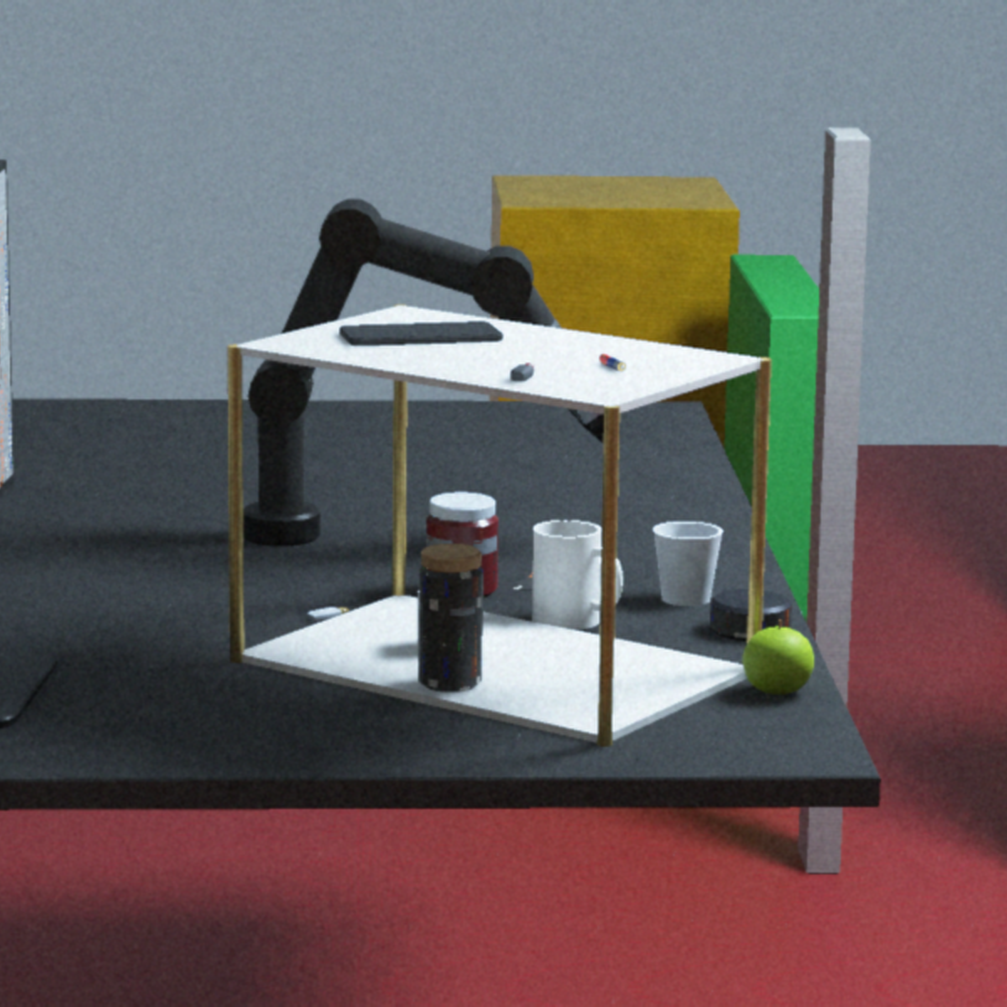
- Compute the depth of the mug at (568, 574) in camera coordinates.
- 3.38 metres.
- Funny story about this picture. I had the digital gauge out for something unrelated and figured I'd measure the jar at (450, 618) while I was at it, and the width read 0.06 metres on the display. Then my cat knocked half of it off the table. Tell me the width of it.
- 0.06 metres.
